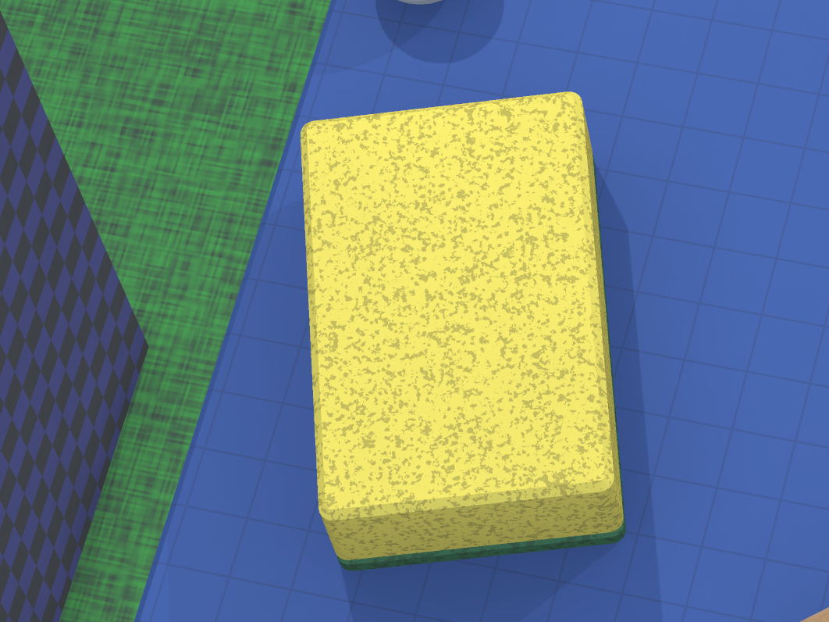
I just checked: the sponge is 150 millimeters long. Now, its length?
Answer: 150 millimeters
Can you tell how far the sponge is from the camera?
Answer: around 1346 millimeters
